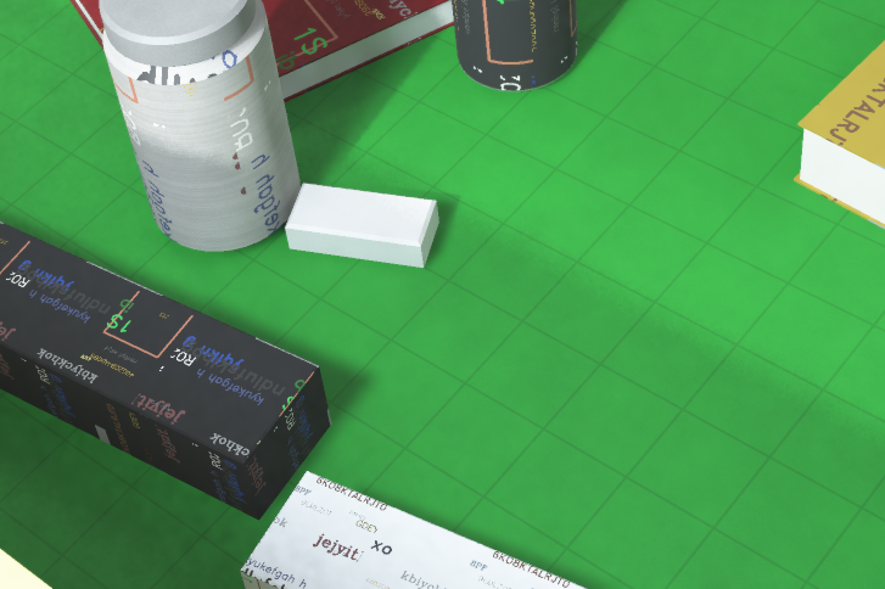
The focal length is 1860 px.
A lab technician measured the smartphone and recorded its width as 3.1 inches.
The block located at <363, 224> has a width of 1.1 inches.
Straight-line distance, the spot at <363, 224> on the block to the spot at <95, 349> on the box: 4.9 inches.
